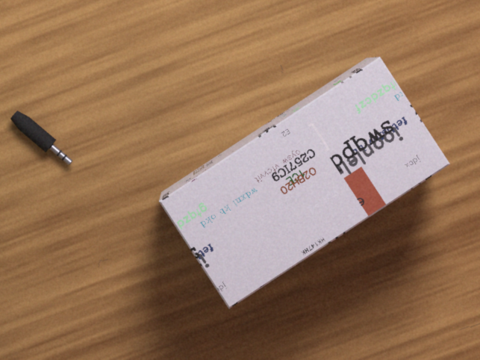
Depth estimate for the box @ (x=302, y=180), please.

approximately 990 millimeters

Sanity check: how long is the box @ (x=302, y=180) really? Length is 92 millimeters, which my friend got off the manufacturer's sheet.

92 millimeters

